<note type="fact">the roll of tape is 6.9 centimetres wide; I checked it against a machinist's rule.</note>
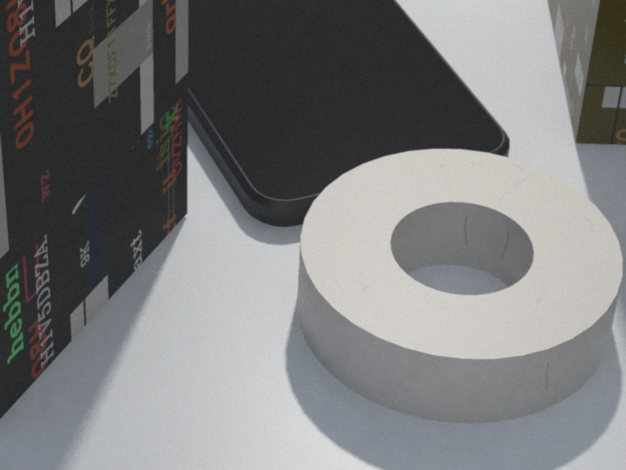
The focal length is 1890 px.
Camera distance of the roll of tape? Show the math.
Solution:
Actual size ≈ 6.9 cm (given)
Edge pixels: (299, 267), (615, 305)
Size in the image = √((615 − 299)² + (305 − 267)²) = 318 px
Depth = focal length × actual size / size in the image = 1890 × 6.9 / 318 = 41.0 cm
